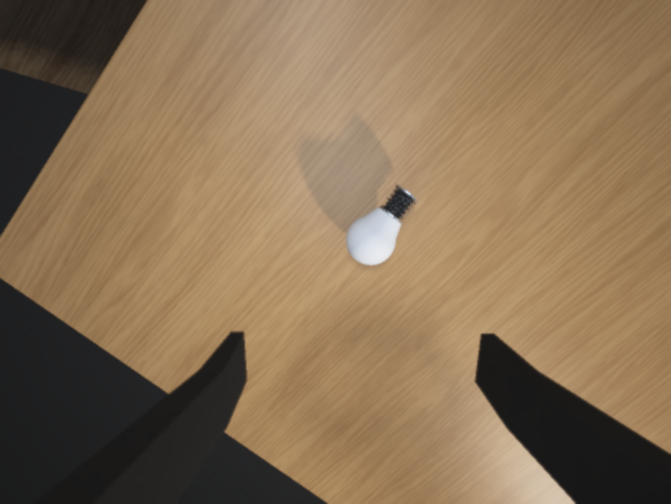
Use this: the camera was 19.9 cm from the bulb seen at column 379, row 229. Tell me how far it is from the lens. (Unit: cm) 19.9 cm
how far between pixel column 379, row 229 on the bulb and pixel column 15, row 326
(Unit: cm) 144.3 cm
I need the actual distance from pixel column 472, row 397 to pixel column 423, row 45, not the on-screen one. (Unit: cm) 25.9 cm
